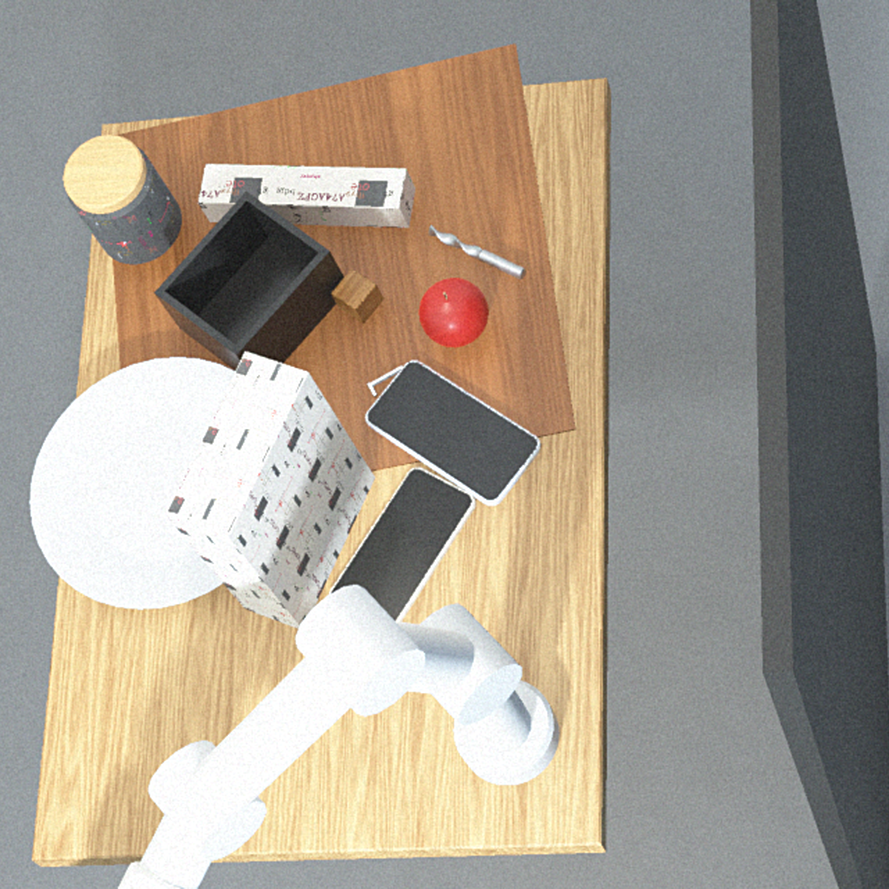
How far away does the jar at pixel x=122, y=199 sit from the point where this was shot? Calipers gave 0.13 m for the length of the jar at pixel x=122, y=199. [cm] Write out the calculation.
Real span = 13.0 cm (your figure)
Opposite edges: (84, 143), (159, 255)
Span in pixels = sqrt((159 - 84)**2 + (255 - 143)**2) = 135 px
Focal length ~ 2600 px
Distance from the camera = focal length * real span / span in pixels = 2600 * 13.0 / 135 = 250.4 cm
